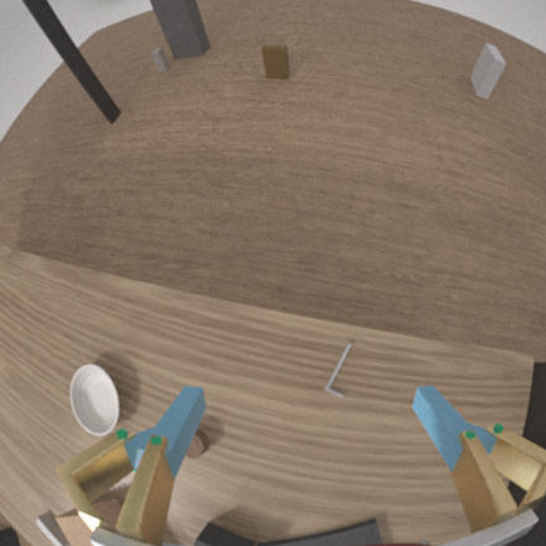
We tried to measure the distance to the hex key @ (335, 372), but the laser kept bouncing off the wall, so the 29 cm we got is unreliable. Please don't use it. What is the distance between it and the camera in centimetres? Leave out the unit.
28.4
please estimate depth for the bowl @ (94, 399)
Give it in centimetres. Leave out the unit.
31.2
